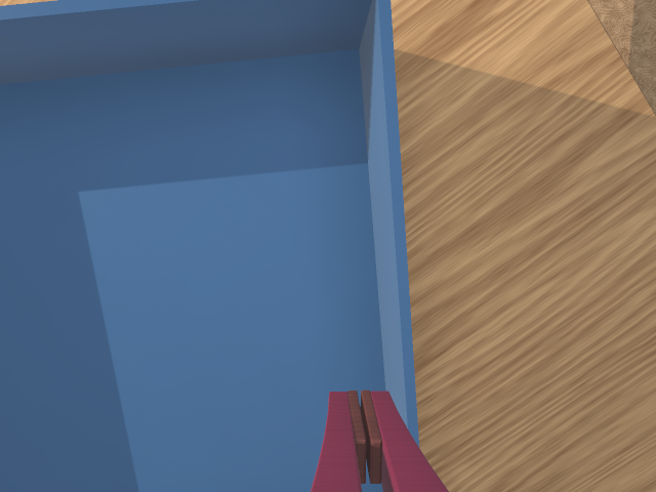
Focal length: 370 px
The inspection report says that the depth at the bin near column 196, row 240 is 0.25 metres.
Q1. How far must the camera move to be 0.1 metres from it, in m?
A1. 0.15

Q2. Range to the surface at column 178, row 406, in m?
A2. 0.269

